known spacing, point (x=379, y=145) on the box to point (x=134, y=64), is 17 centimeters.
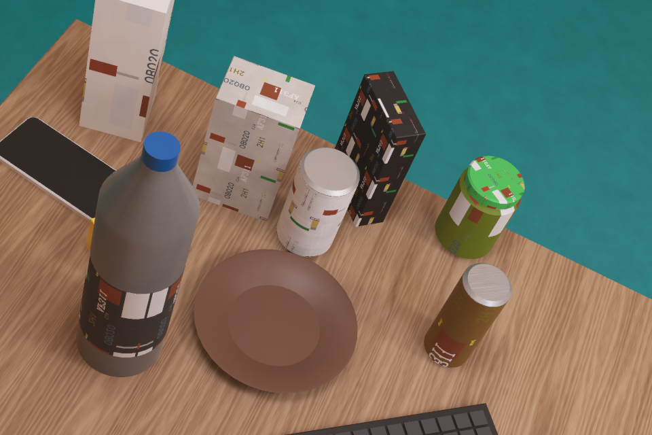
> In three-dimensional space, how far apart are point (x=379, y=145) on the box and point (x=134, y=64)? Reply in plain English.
A straight line from point (x=379, y=145) on the box to point (x=134, y=64) would be 17 centimeters long.
